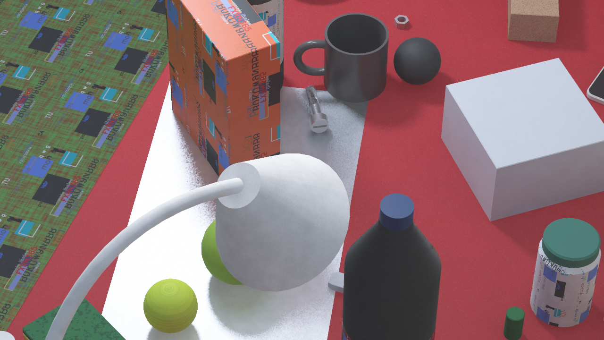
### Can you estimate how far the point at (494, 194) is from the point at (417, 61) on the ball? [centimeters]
22

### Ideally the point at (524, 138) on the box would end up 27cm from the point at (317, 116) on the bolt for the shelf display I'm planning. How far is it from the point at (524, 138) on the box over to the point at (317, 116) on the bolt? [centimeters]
25

